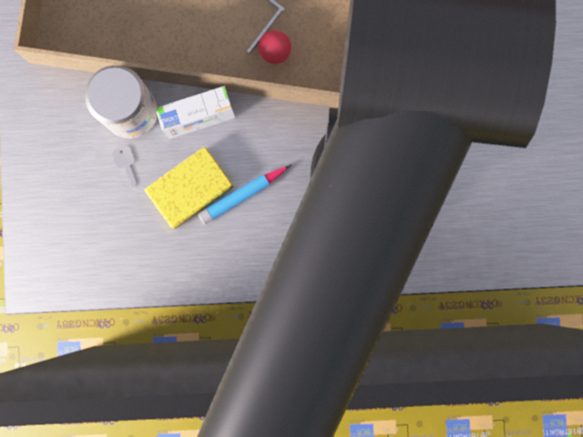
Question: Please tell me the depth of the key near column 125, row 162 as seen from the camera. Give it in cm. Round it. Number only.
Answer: 133

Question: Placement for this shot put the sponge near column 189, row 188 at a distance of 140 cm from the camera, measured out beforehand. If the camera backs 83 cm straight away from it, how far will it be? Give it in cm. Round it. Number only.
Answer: 223

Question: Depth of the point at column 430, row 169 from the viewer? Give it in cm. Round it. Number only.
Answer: 72

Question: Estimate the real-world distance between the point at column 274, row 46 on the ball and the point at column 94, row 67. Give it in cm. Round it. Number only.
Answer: 23

